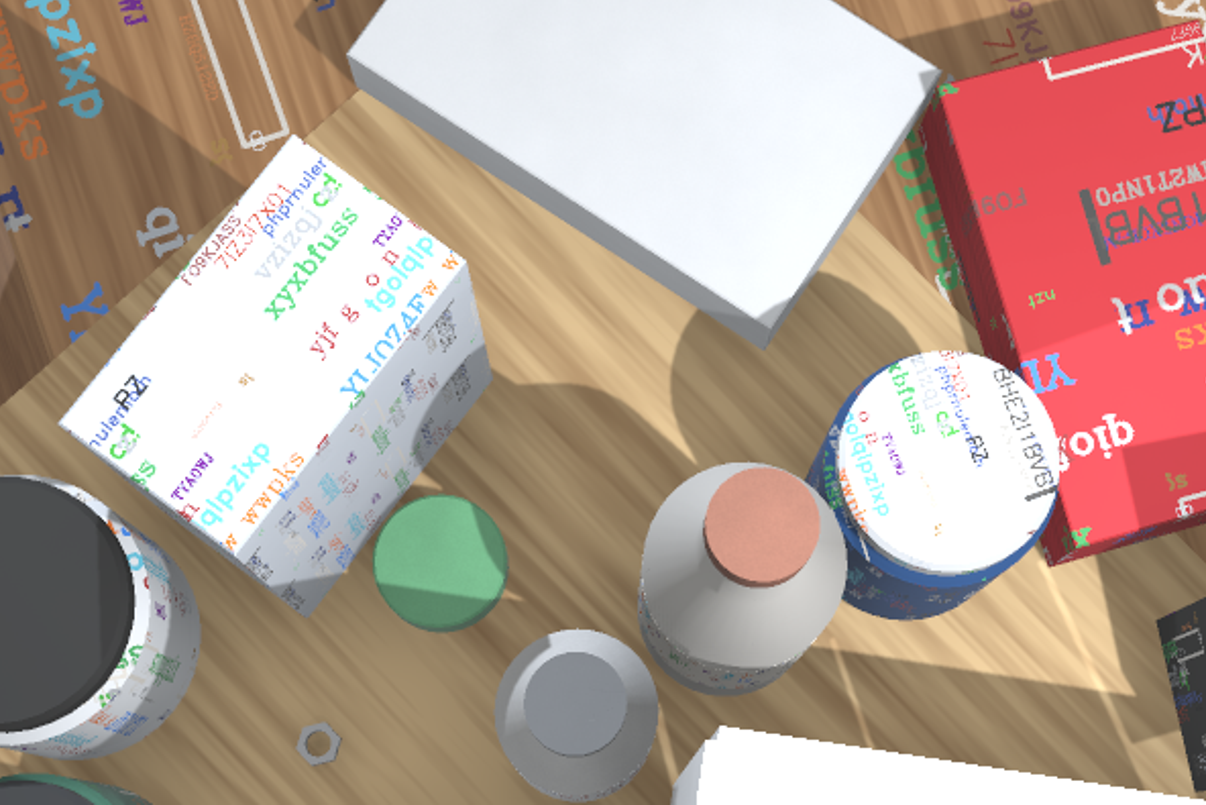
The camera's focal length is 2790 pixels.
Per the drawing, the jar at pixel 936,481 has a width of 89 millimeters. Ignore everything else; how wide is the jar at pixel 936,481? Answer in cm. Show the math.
Actual span: about 8.9 cm (your figure)
Answer: 8.9 cm
